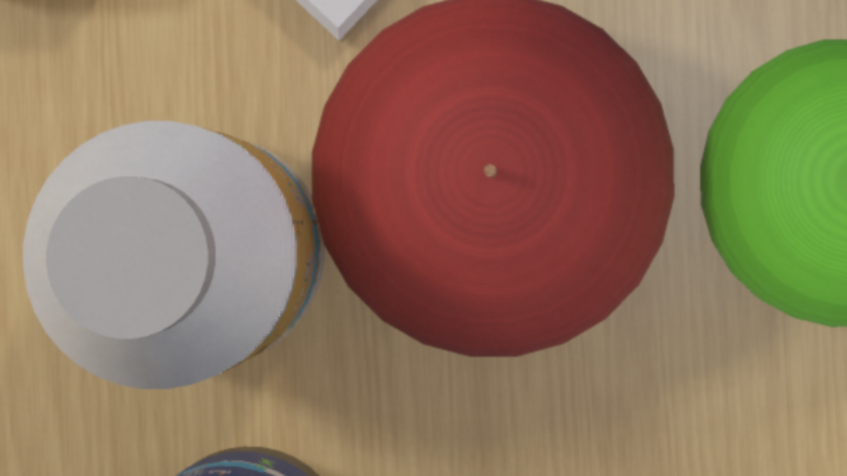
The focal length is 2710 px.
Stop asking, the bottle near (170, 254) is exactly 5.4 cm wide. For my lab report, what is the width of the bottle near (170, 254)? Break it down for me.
Physical size ≈ 5.4 cm (your figure)
Answer: 5.4 cm
